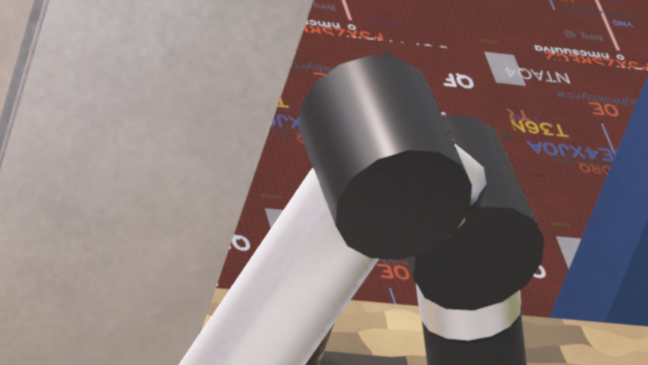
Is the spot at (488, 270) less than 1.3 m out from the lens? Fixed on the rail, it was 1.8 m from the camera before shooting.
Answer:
No
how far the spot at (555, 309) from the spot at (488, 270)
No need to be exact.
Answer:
~1.6 m
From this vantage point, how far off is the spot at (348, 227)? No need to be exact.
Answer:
~1.7 m
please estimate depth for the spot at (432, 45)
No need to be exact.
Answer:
~4 m
